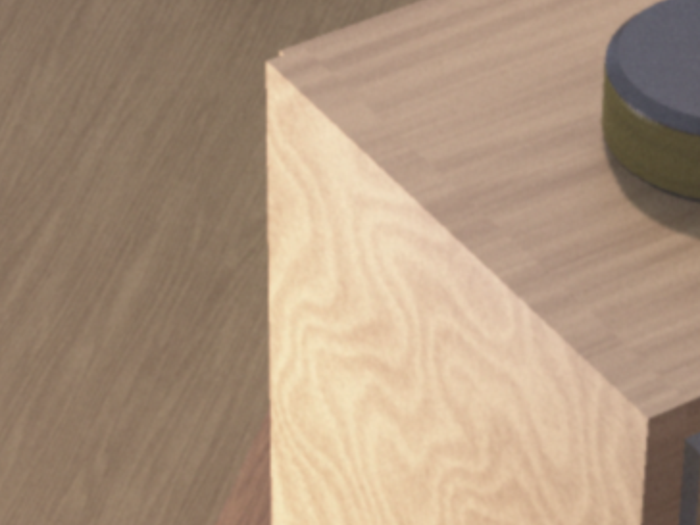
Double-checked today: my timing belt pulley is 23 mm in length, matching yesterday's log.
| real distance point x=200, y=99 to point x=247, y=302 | 313 mm |
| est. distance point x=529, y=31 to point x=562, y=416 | 177 mm |
